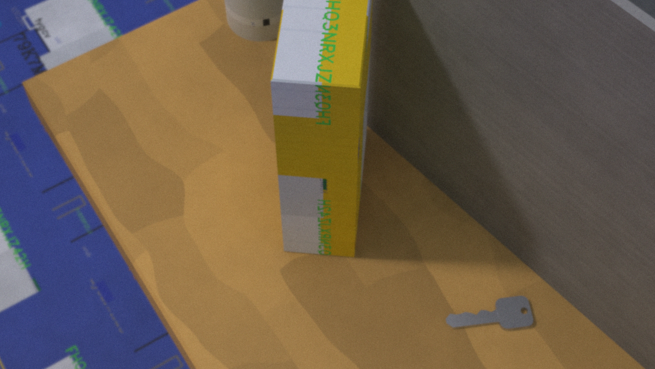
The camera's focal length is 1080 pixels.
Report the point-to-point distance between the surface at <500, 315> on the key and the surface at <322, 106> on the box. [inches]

6.9 inches.

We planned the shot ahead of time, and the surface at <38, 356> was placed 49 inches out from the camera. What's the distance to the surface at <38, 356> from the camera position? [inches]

49 inches.

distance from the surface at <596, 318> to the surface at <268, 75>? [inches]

9.5 inches.

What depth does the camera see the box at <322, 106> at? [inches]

18.6 inches.

